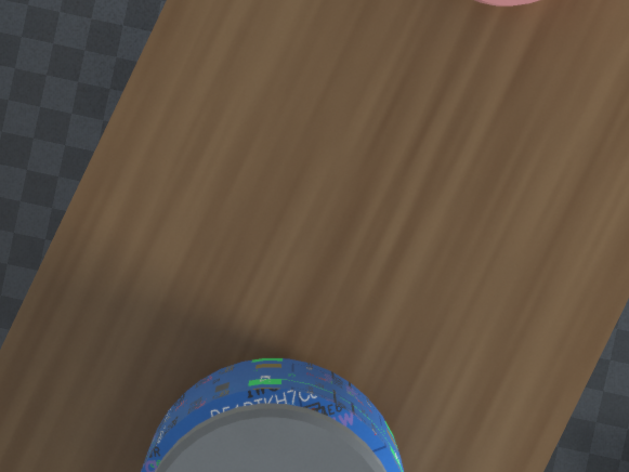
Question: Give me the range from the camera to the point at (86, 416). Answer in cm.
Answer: 87.7 centimetres.

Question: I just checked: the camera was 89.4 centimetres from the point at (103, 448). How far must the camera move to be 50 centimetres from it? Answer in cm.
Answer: 39.4 centimetres.

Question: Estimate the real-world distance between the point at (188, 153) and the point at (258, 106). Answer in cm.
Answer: 2.4 centimetres.

